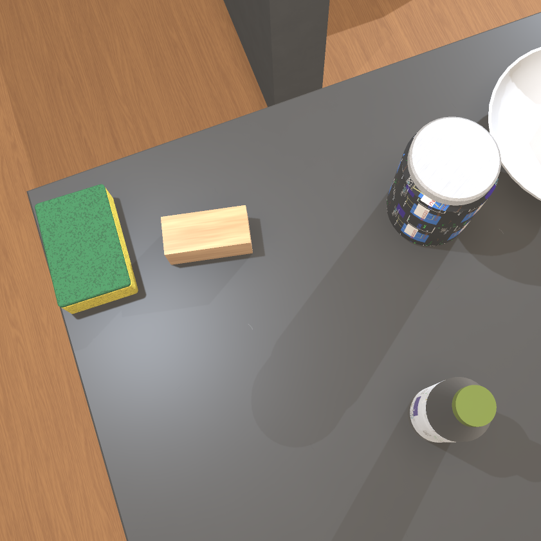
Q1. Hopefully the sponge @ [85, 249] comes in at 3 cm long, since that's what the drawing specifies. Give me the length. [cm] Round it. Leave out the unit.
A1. 11

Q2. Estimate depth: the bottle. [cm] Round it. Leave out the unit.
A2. 54

